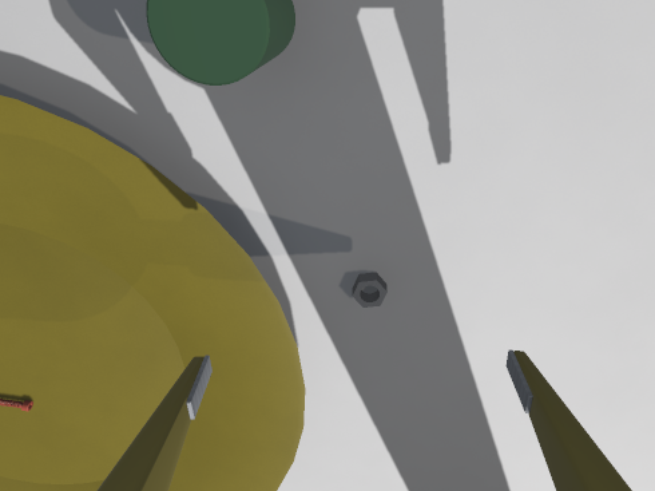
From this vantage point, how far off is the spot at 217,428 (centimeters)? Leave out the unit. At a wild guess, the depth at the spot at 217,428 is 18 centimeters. 23.6
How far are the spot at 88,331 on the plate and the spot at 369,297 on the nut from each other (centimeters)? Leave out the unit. 12.5
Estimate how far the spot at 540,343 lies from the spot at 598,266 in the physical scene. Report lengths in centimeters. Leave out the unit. 4.4
